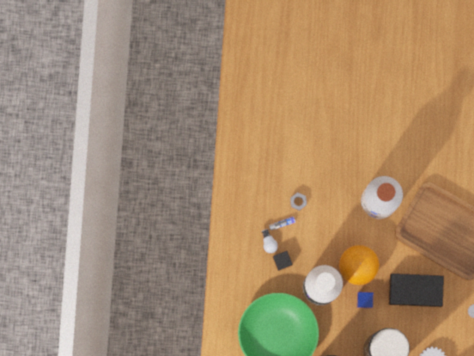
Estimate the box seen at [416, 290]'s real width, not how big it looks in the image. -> Roughly 0.05 m.
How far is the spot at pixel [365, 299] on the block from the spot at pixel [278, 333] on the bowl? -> Roughly 0.16 m.
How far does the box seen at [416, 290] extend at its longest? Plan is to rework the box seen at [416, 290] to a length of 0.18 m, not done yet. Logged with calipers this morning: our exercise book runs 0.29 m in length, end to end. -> Roughly 0.09 m at its longest.
